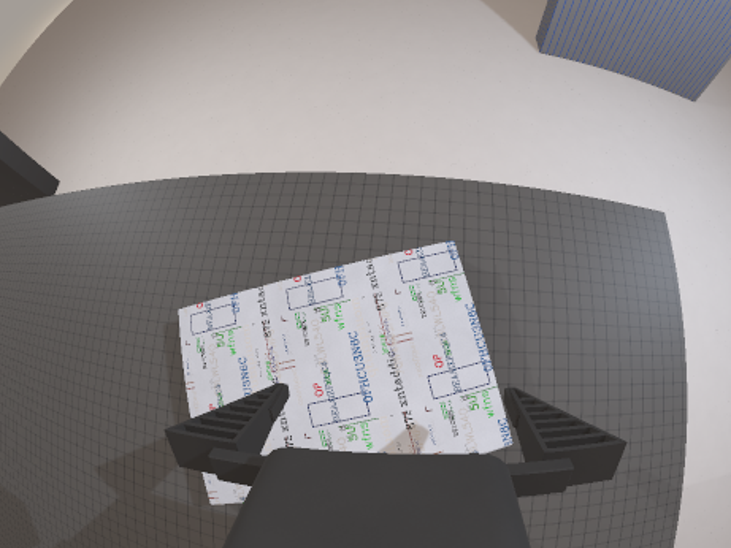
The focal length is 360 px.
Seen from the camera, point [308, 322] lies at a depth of 21.2 centimeters.
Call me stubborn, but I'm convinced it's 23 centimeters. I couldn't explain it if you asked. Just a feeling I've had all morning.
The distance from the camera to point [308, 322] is 21.2 centimeters.
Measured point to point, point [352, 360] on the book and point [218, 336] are 8.9 centimeters apart.
